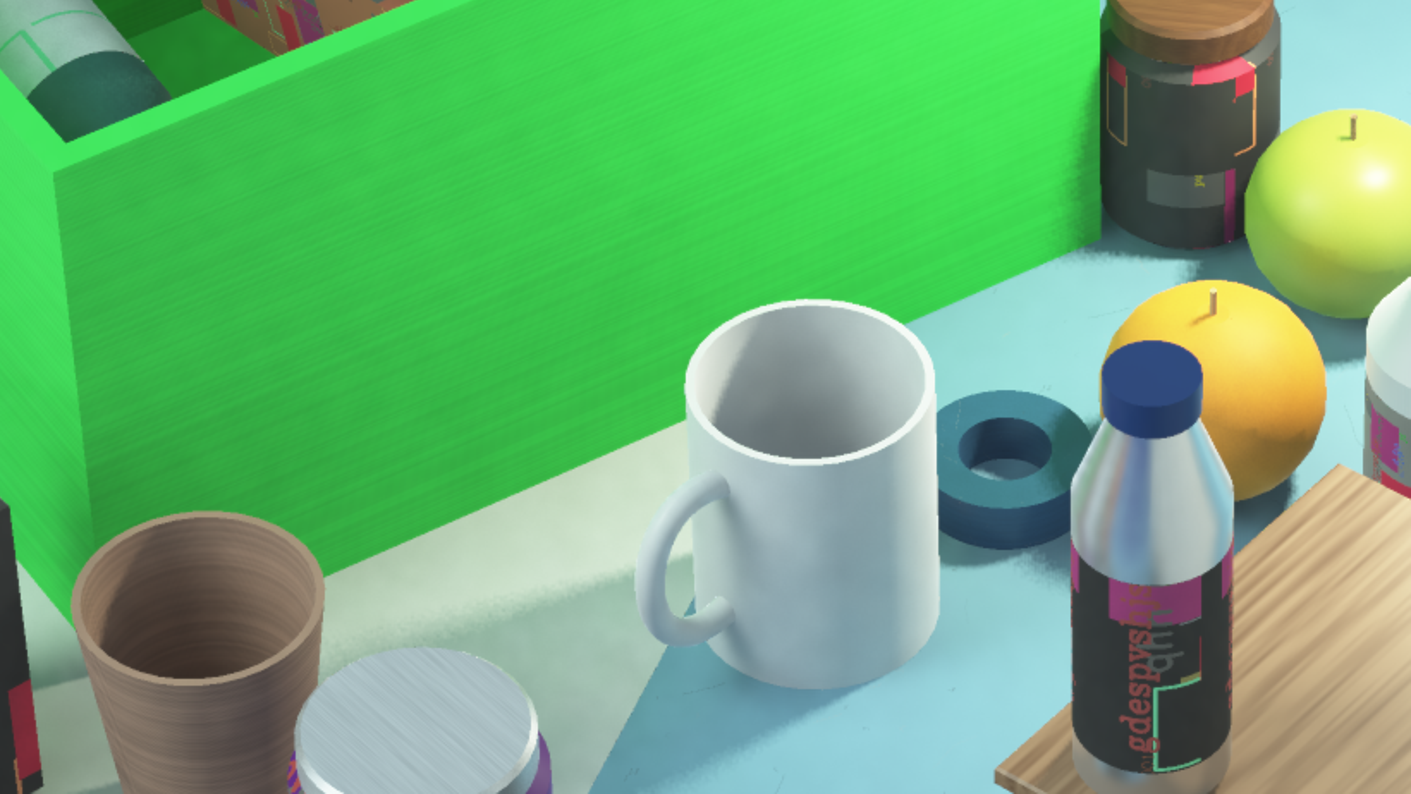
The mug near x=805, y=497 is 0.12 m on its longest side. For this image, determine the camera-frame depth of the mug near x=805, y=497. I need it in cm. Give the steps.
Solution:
True size ≈ 12.0 cm (your figure)
Edge pixels: (787, 301), (787, 686)
Size in pixels = 686 - 301 = 385 px
Focal length ≈ 8070 px
Distance = focal length · true size / size in pixels = 8070 · 12.0 / 385 = 251.5 cm
